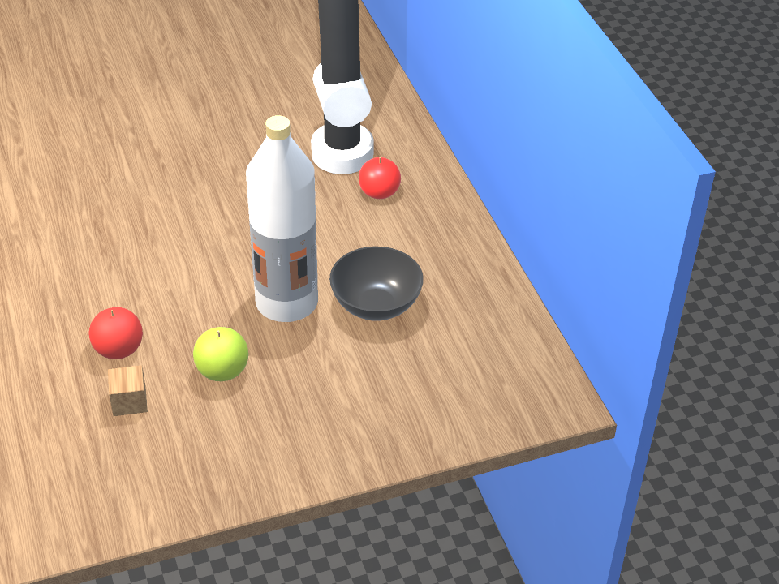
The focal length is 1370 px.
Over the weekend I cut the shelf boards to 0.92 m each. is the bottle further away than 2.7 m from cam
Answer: no
